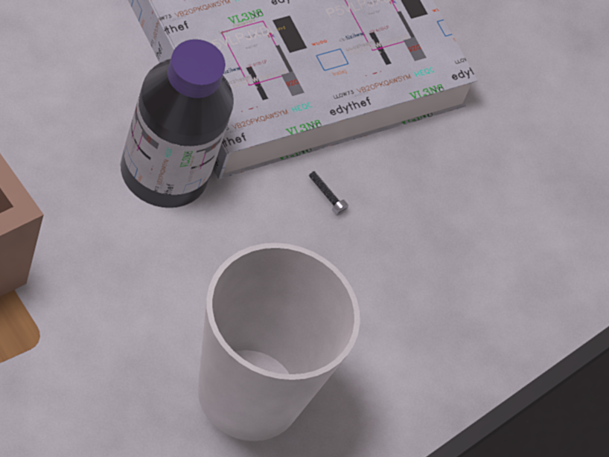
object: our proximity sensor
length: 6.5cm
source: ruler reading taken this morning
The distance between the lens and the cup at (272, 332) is 160cm.
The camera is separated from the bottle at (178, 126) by 159cm.
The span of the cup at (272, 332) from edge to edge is 8cm.
